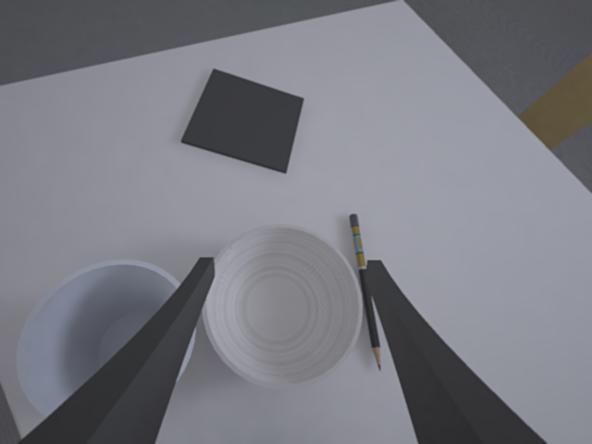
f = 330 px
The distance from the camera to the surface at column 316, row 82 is 39.1 cm.
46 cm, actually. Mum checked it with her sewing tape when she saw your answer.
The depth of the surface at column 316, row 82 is 46 cm.
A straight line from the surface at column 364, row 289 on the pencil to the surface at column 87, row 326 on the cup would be 24.3 cm long.
